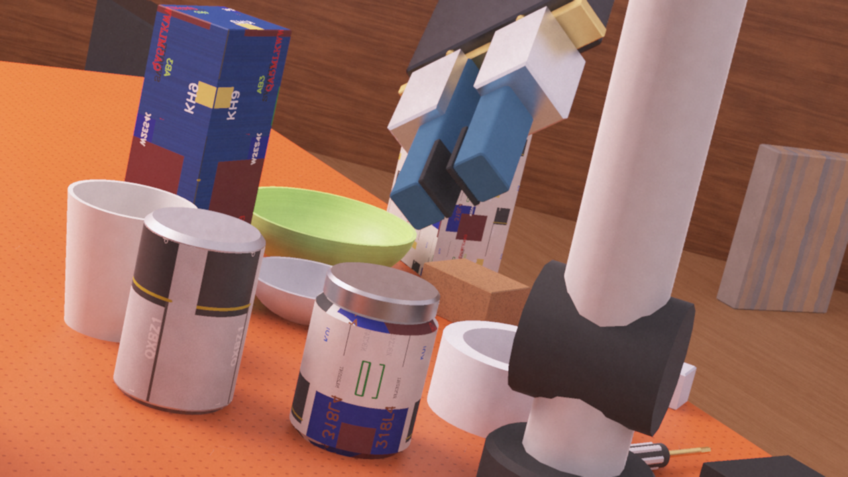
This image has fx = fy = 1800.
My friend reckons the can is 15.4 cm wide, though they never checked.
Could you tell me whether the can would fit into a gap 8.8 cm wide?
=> Yes
